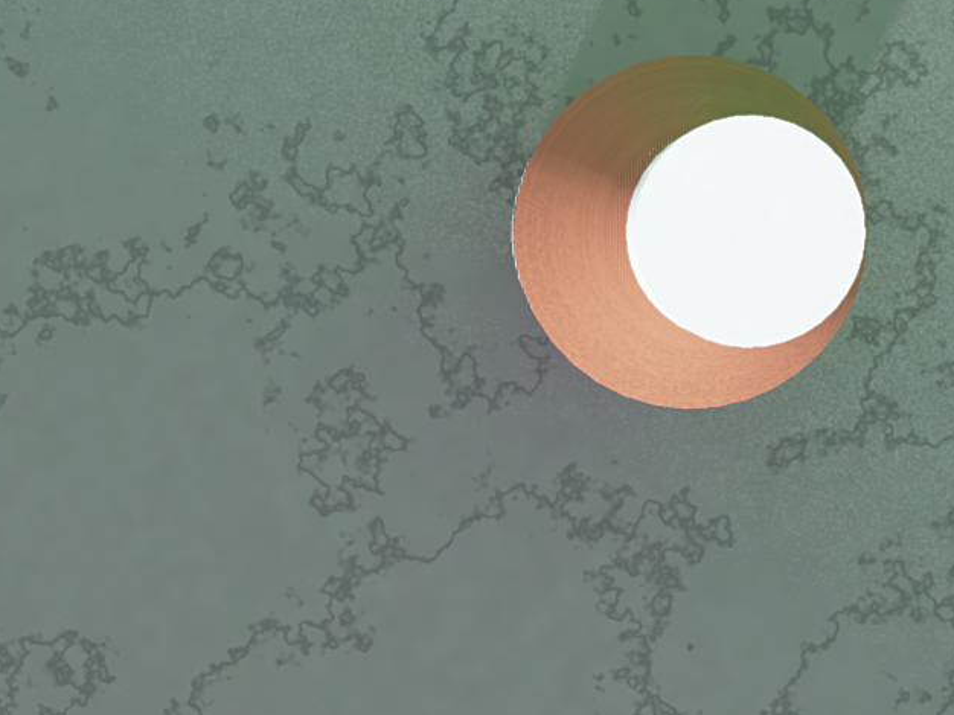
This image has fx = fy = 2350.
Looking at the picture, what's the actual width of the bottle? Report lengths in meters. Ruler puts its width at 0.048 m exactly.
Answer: In reality, the bottle is 0.048 m wide.
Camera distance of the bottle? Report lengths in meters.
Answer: The bottle is at a depth of 0.249 m.
